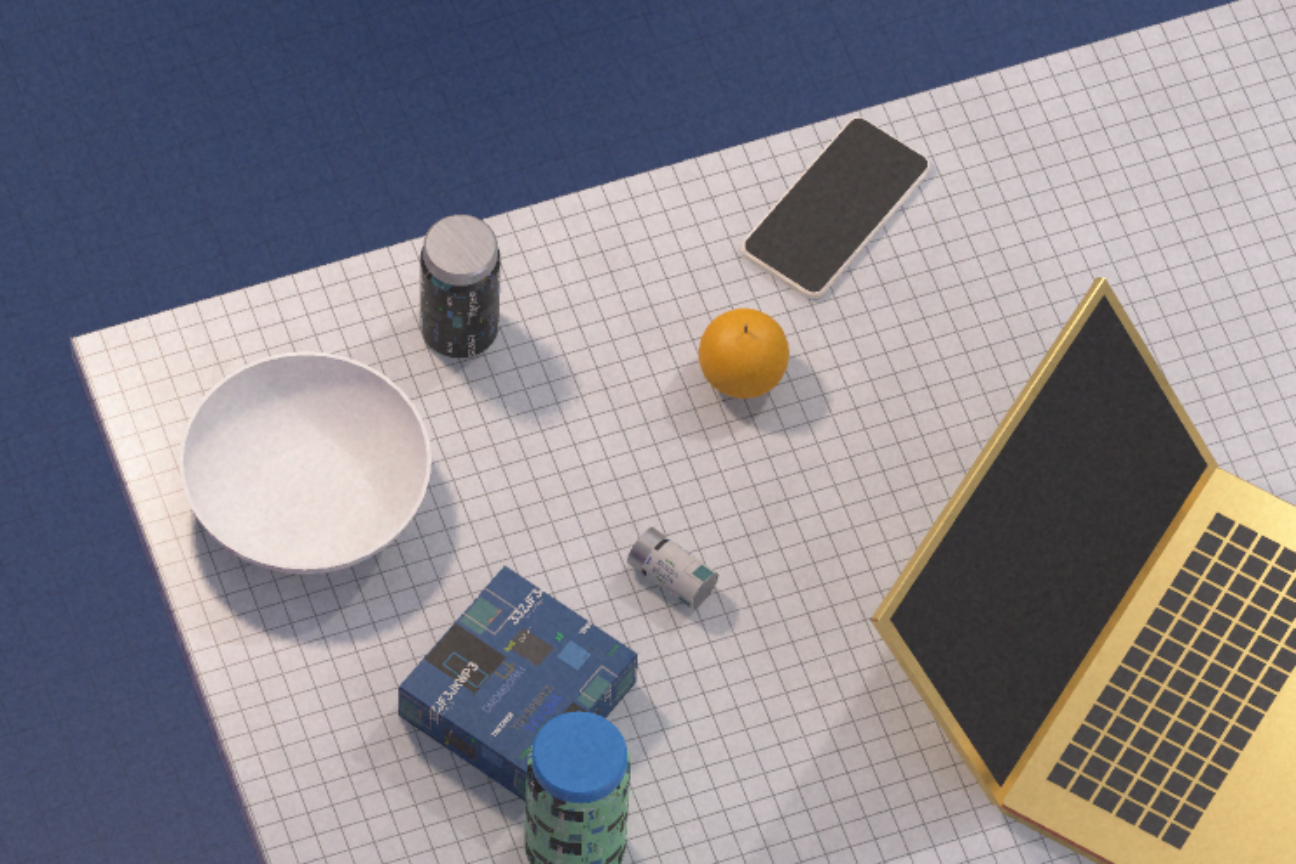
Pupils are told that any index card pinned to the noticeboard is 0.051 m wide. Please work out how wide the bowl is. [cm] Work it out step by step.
Depth ≈ 518.1 cm
Opposite edges: (180, 462), (430, 462)
Size in pixels = 430 - 180 = 250 px
Focal length ≈ 6960 px
Actual size = depth × size in pixels / focal length = 518.1 × 250 / 6960 = 18.6 cm
